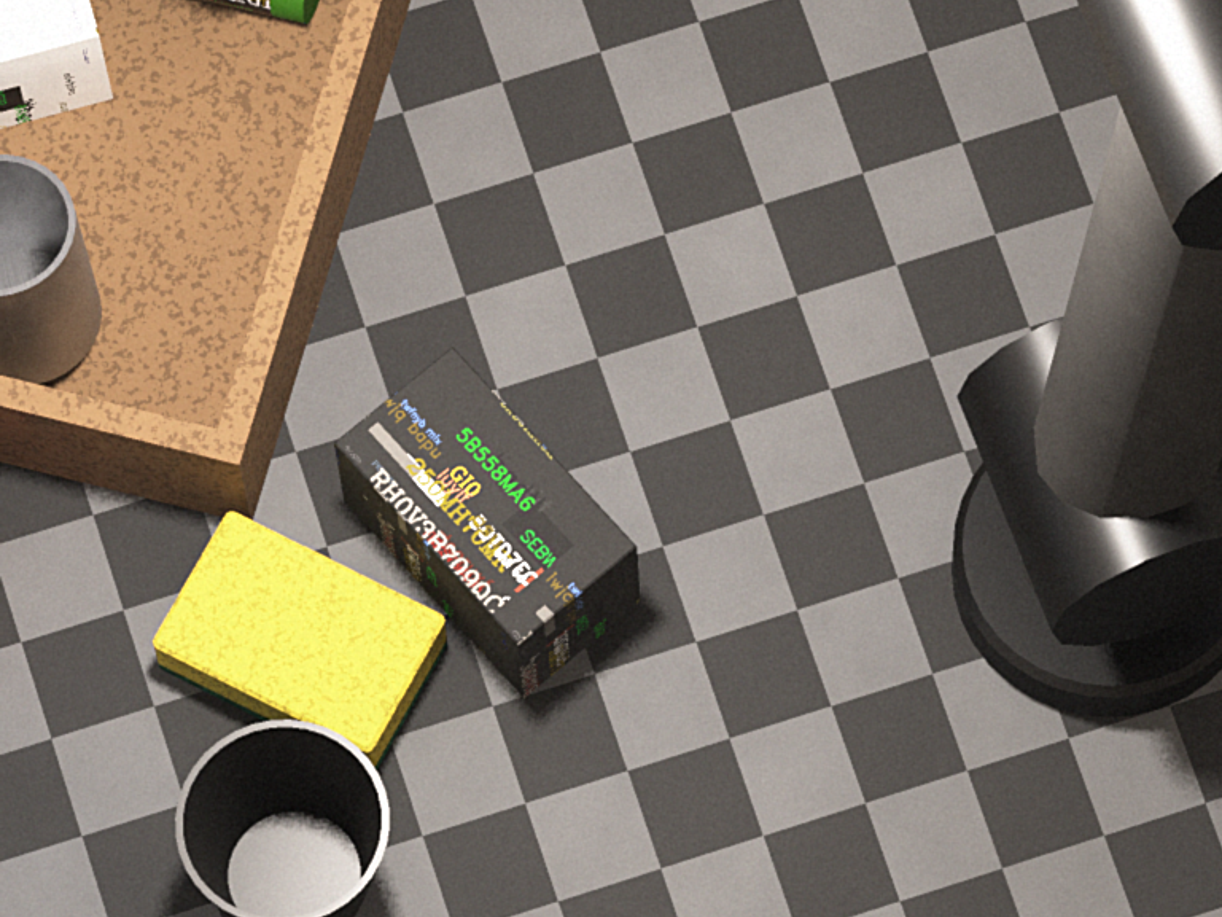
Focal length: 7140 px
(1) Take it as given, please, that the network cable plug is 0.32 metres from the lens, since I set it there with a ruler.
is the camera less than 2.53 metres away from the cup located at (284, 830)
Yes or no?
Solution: No.
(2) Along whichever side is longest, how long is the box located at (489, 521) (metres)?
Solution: Roughly 0.14 metres.
